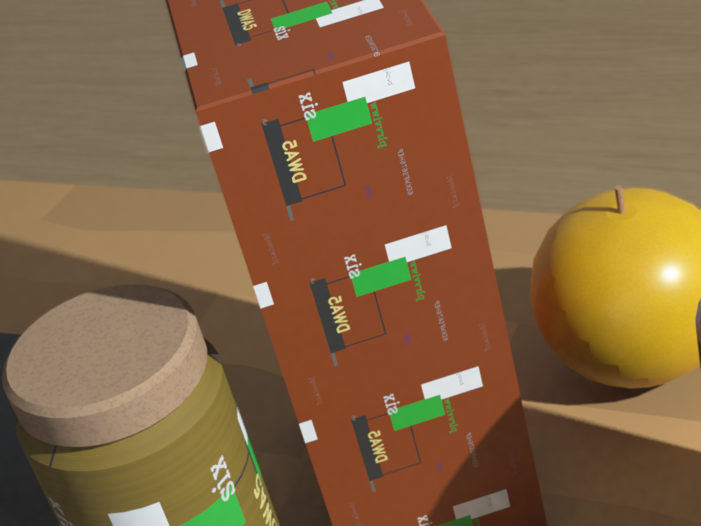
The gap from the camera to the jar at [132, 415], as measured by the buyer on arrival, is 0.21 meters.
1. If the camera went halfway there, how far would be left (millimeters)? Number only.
105
